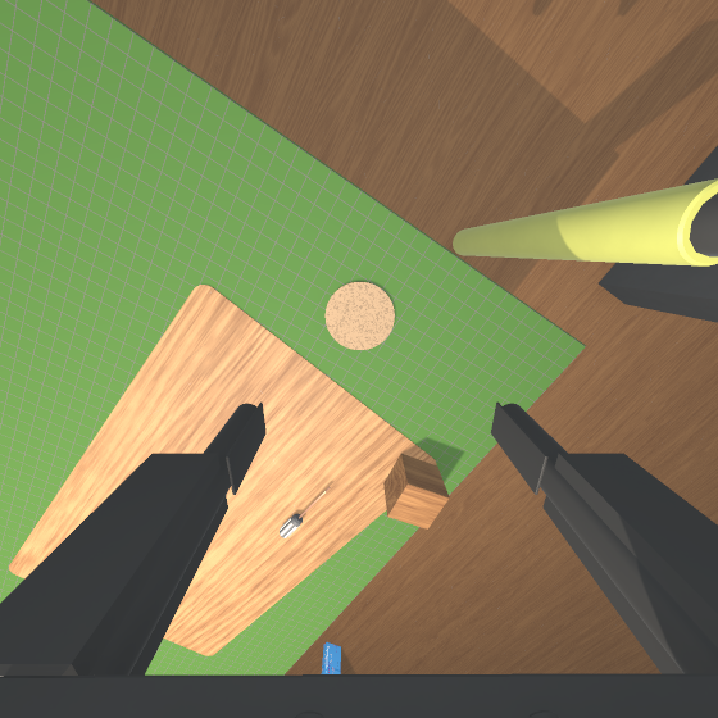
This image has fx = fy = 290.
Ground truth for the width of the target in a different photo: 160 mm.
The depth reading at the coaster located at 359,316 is 362 mm.
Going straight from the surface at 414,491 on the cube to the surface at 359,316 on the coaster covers 241 mm.
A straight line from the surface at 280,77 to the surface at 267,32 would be 107 mm long.
